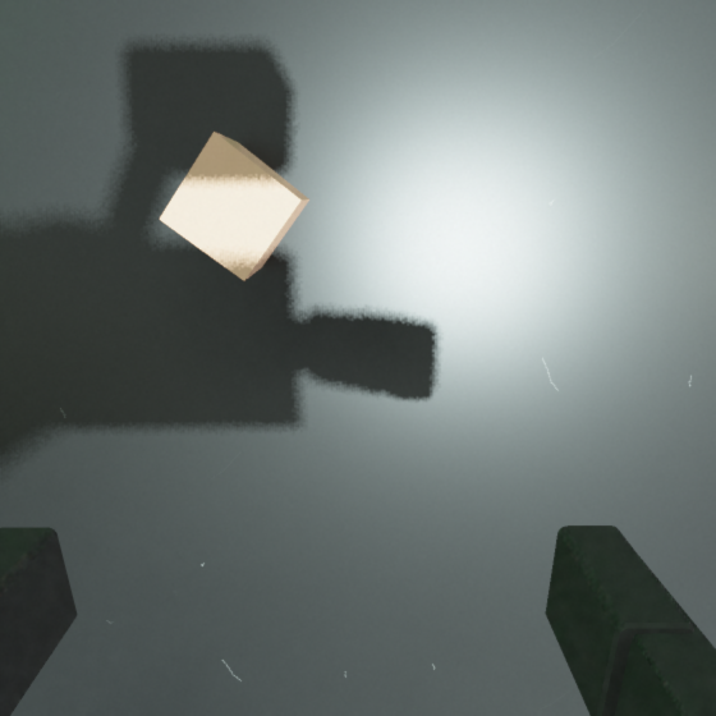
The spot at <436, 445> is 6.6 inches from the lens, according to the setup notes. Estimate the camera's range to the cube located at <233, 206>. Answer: Seen from the camera, the cube located at <233, 206> lies at a depth of 4.6 inches.
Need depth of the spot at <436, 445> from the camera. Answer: The camera is separated from the spot at <436, 445> by 6.6 inches.
